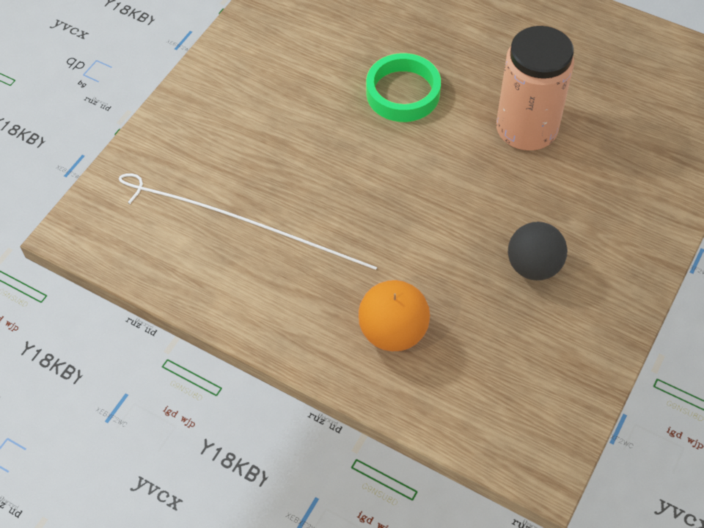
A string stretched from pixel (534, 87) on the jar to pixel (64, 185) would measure 1.229 m.
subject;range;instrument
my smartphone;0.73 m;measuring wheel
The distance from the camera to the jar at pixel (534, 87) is 1.23 m.
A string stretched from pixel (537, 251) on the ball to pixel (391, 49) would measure 0.394 m.
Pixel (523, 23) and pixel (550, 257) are 0.413 m apart.
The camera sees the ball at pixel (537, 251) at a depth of 1.184 m.
